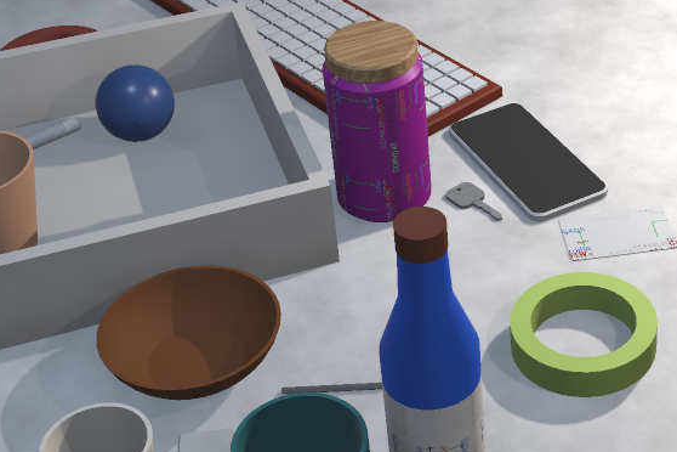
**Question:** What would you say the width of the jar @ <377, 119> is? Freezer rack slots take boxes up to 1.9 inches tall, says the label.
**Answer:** 3 inches

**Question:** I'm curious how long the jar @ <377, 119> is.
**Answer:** 6.4 inches

